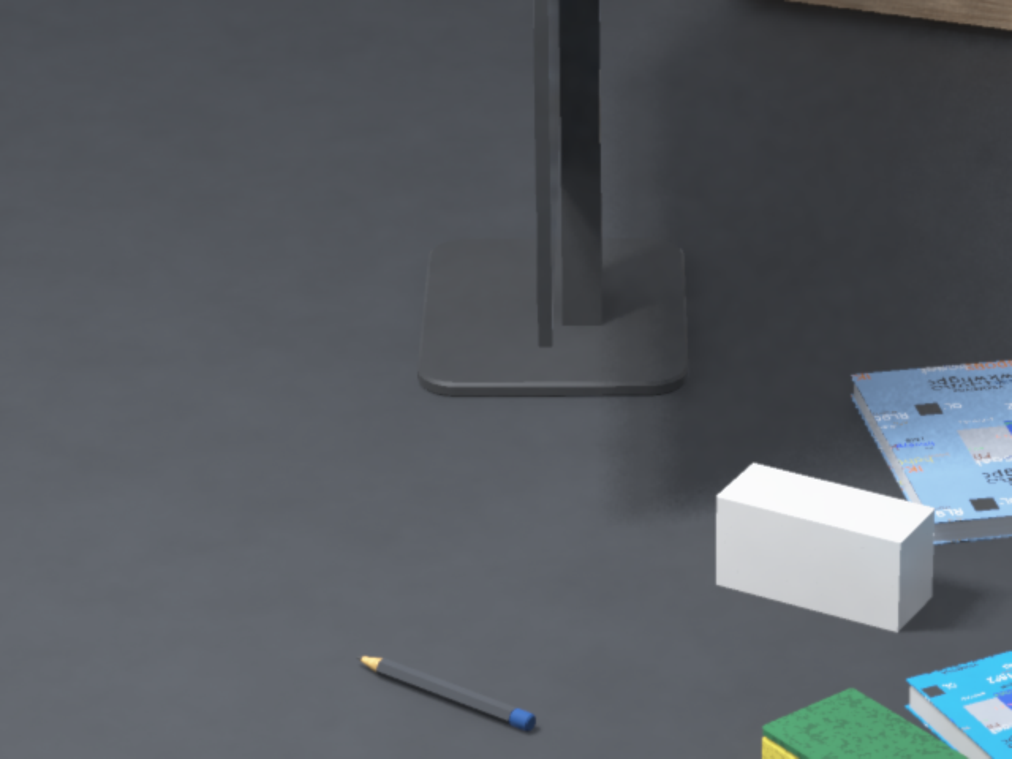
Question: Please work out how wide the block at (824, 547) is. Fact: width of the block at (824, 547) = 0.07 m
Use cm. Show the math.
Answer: Physical span = 7.0 cm, as given
So the width is 7.0 cm.
